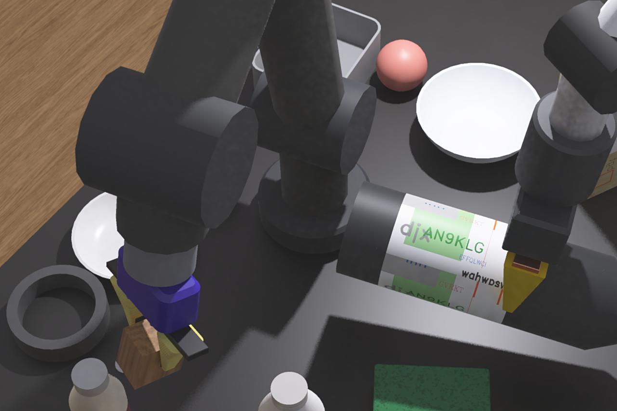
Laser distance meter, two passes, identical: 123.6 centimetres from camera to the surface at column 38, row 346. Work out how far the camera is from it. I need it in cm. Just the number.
123.6
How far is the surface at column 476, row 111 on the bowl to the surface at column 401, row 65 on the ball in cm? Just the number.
9.8
